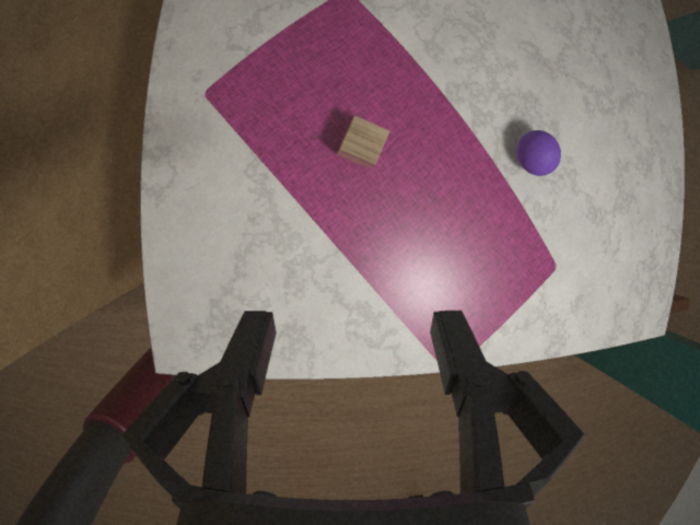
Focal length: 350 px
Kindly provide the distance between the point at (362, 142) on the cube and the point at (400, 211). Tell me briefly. Around 9.4 centimetres.
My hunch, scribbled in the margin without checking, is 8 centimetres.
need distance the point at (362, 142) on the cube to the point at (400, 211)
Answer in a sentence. My estimate is 9.4 centimetres.
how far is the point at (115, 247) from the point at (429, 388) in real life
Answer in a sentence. I'd say 126.8 centimetres.
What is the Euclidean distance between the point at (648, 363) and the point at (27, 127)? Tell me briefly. Around 190.1 centimetres, point to point.
